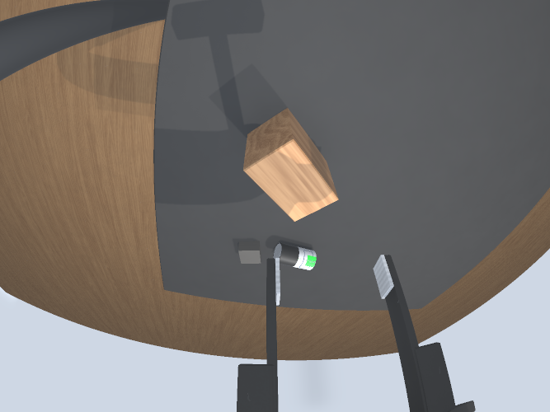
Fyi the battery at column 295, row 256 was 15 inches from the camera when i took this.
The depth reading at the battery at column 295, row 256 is 15 inches.
